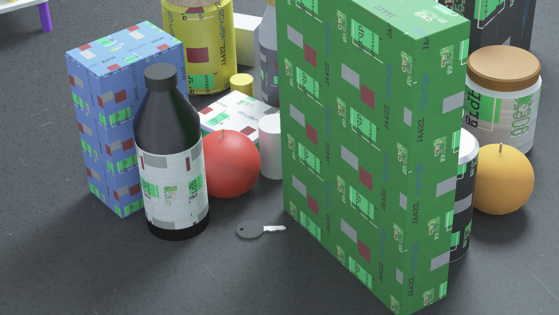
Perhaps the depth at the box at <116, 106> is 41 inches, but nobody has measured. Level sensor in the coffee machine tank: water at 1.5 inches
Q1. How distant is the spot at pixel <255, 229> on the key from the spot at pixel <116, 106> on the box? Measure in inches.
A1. 7.2 inches

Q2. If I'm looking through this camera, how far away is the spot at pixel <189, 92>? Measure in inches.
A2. 46.1 inches

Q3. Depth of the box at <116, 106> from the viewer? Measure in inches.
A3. 36.2 inches

